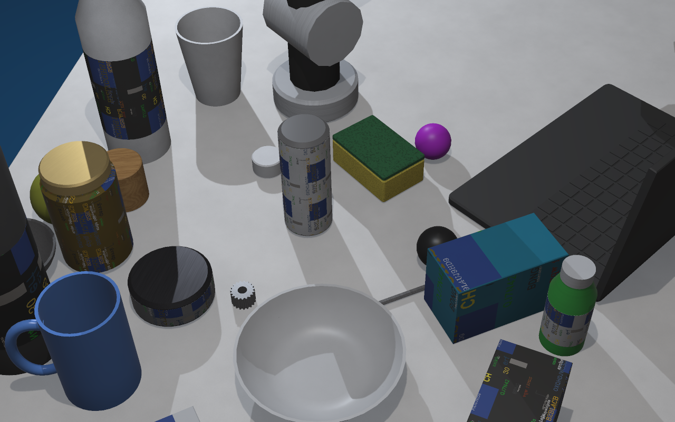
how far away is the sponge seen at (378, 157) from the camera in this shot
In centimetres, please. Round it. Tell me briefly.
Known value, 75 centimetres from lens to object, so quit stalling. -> 75 centimetres from the camera.
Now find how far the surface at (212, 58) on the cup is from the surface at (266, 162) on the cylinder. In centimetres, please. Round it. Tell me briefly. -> I get 11 centimetres.
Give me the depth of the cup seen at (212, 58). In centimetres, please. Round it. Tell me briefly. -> Depth: 80 centimetres.
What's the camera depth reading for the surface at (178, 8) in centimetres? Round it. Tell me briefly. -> 97 centimetres.
